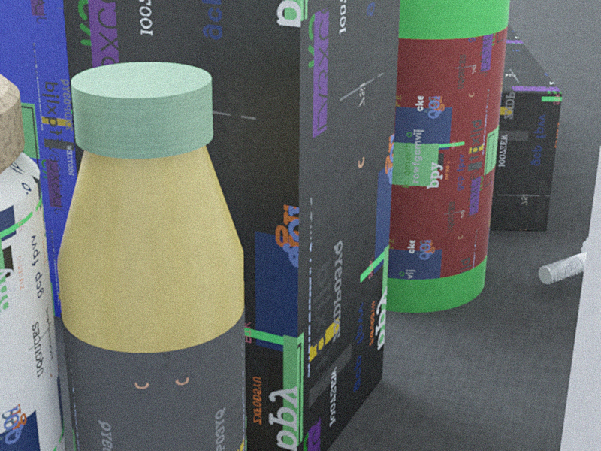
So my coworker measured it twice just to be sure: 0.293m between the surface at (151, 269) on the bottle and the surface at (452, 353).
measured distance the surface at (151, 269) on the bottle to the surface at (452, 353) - 0.293m
